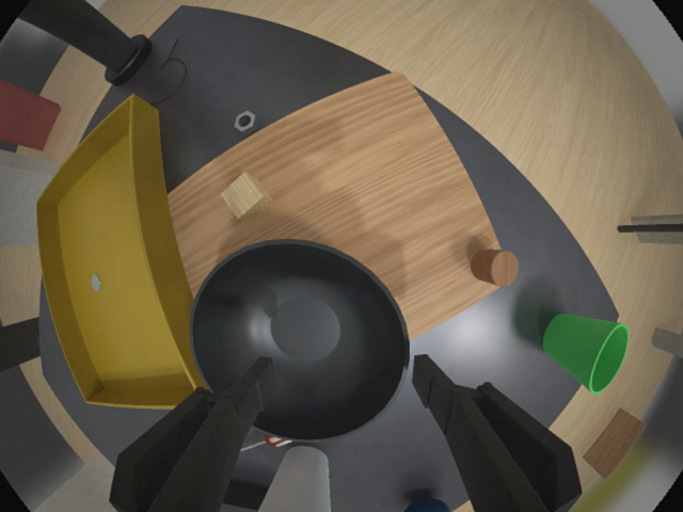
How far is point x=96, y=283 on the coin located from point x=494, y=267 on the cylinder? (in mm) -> 440 millimetres
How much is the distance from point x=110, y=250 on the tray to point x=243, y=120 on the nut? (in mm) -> 224 millimetres
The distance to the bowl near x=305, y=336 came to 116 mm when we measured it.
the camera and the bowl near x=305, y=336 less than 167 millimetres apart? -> yep
